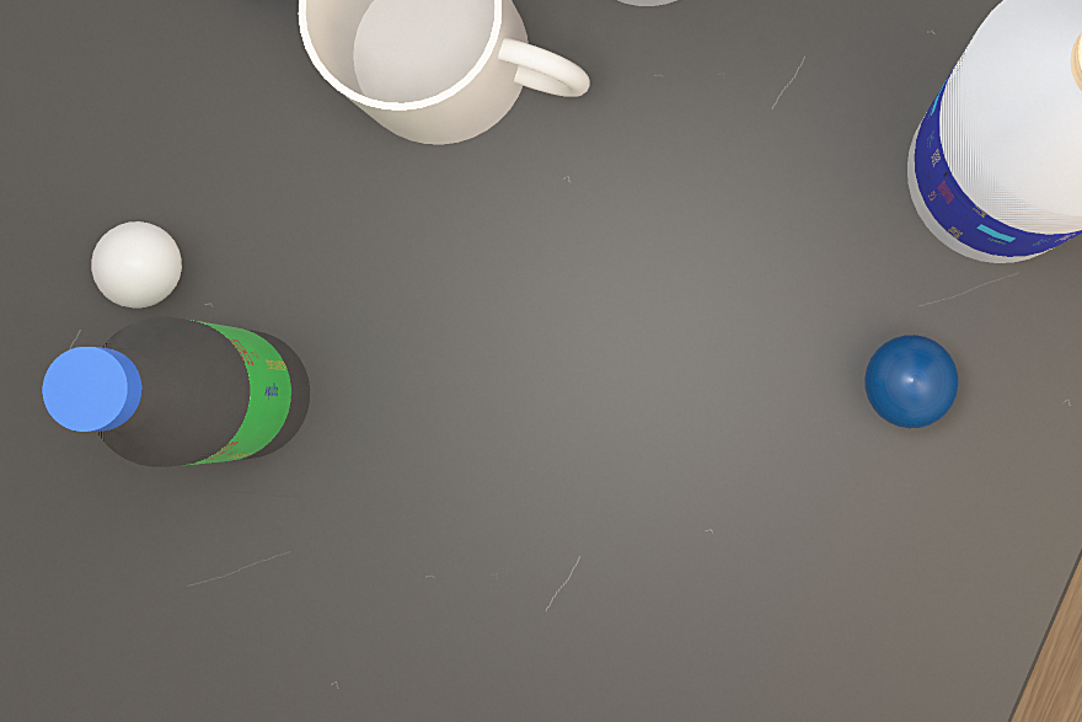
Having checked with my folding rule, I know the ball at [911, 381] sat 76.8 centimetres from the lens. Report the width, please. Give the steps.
Distance from the camera = 76.8 cm (your figure)
Edge pixels: (878, 414), (944, 348)
Size in the image = sqrt((944 - 878)^2 + (414 - 348)^2) = 93 px
Focal length: about 2000 px
True size = distance from the camera * size in the image / focal length = 76.8 * 93 / 2000 = 3.6 cm
